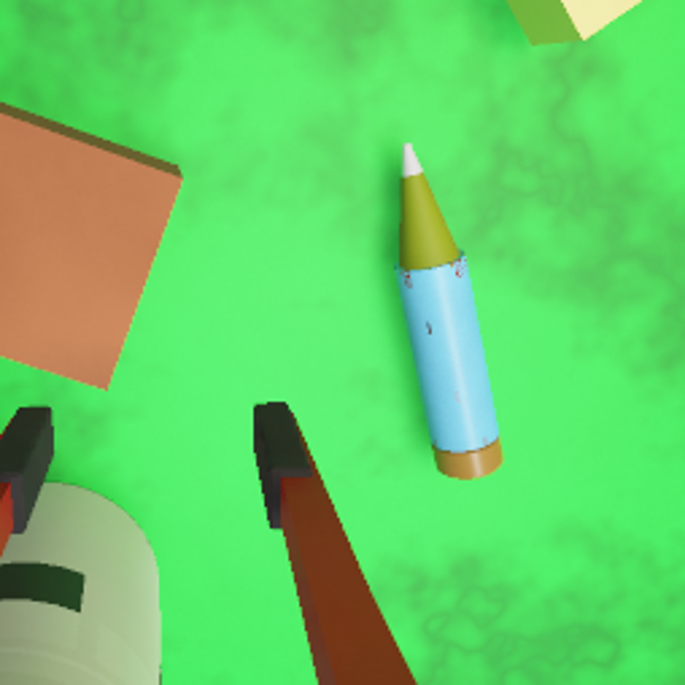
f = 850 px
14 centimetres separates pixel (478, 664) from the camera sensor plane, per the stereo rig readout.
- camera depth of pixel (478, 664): 14 centimetres.
